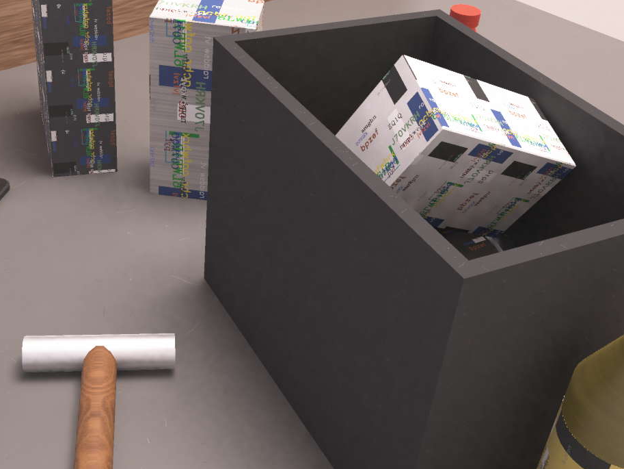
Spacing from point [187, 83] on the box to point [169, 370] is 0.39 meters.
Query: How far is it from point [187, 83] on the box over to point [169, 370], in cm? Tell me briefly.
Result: Straight-line distance, point [187, 83] on the box to point [169, 370]: 39 cm.
